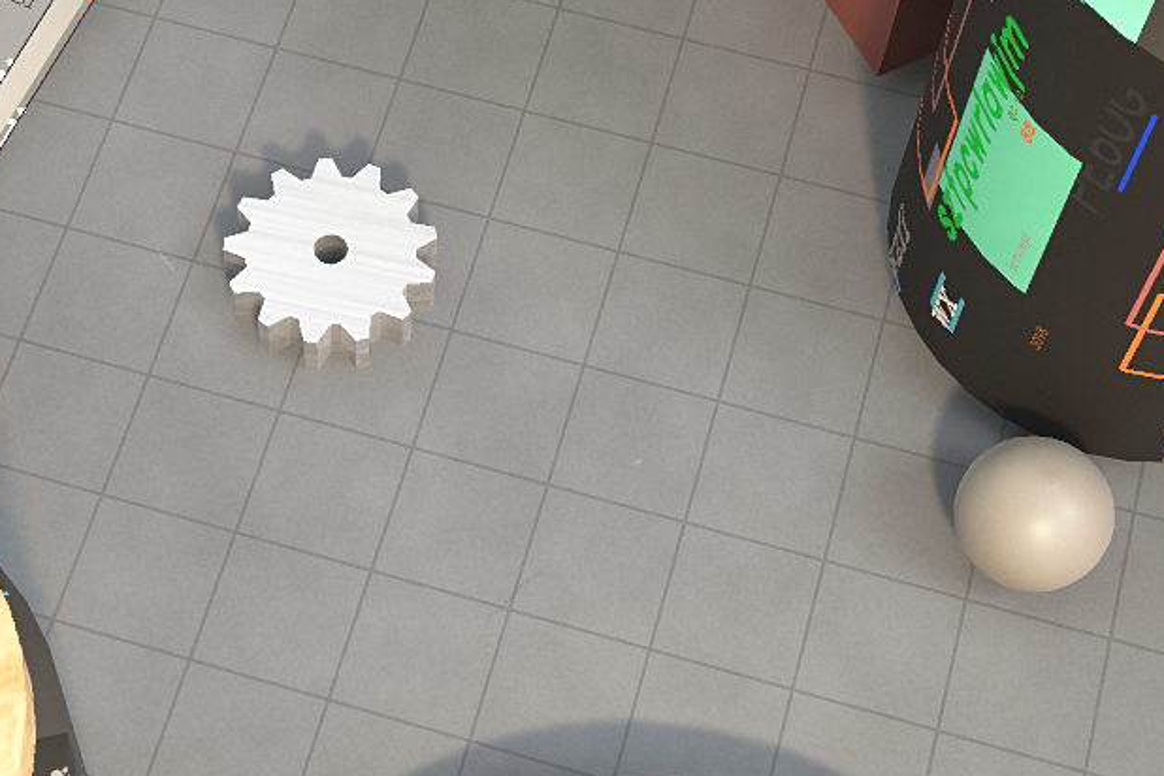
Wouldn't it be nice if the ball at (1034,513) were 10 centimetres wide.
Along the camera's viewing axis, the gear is 49 centimetres out.
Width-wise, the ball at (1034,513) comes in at 3 centimetres.
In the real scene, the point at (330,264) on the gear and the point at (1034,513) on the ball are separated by 13 centimetres, point to point.
